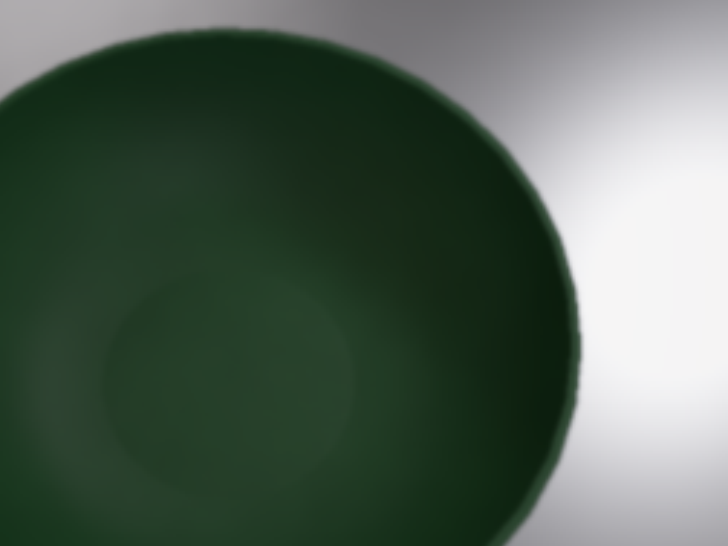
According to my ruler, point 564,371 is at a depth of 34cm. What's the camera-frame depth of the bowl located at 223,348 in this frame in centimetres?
38.9cm
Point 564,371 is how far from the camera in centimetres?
34cm
